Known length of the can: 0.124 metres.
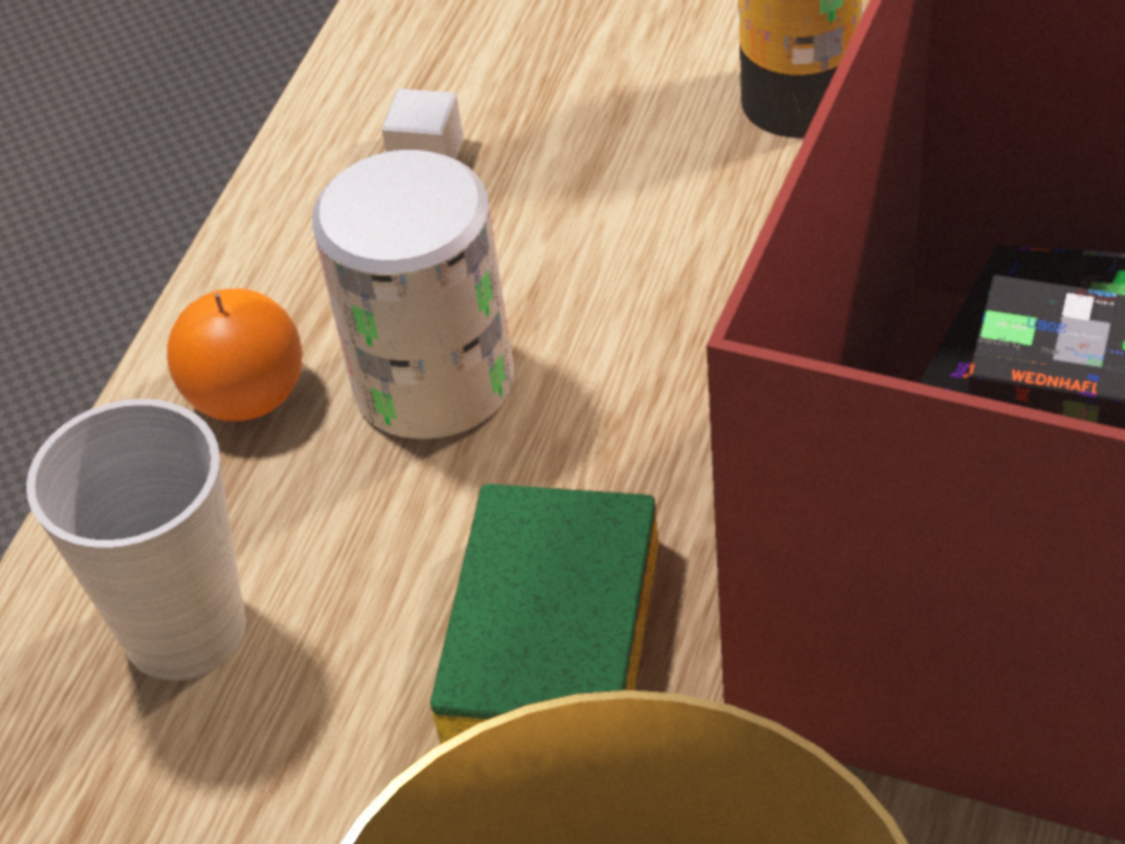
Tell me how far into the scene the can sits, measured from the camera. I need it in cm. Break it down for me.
Actual span = 12.4 cm (given)
Edges: (389, 151), (437, 437)
Apparent span = √((437 − 389)² + (437 − 151)²) = 290 px
Focal length ≈ 2120 px
Distance from the camera = focal length × actual span / apparent span = 2120 × 12.4 / 290 = 90.6 cm
